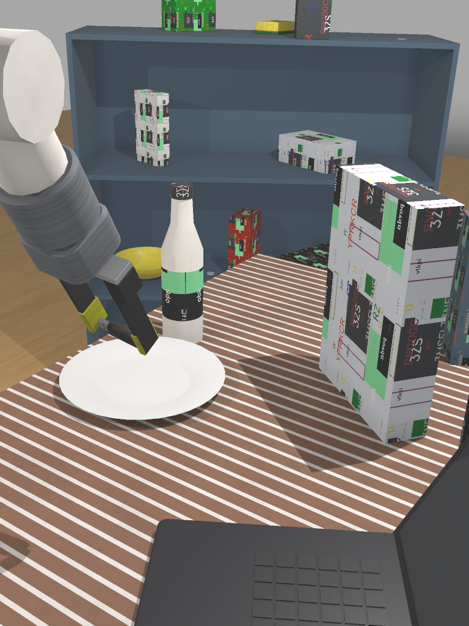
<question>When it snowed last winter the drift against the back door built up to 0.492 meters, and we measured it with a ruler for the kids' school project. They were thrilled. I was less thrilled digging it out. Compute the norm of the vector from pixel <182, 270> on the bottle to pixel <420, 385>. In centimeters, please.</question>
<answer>36.3 cm.</answer>
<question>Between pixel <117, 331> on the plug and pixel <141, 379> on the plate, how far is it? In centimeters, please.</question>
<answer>30.8 cm.</answer>
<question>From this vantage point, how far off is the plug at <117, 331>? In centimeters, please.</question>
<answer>63.7 cm.</answer>
